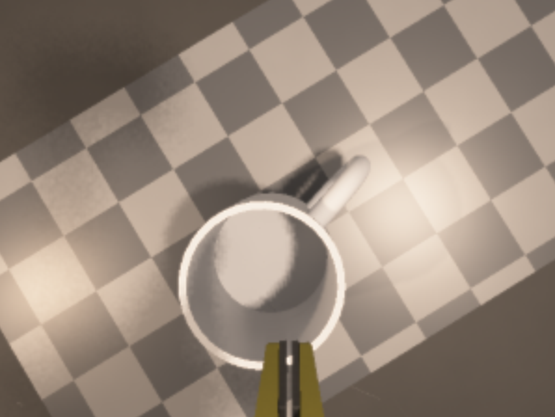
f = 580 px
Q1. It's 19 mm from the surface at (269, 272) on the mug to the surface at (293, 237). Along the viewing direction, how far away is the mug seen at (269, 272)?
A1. About 263 mm

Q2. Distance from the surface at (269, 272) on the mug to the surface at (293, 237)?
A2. 19 mm

